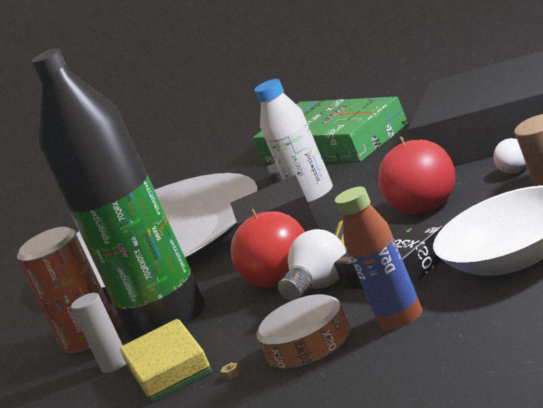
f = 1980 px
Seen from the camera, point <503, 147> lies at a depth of 6.7ft.
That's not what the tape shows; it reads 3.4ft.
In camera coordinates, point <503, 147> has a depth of 3.4ft.
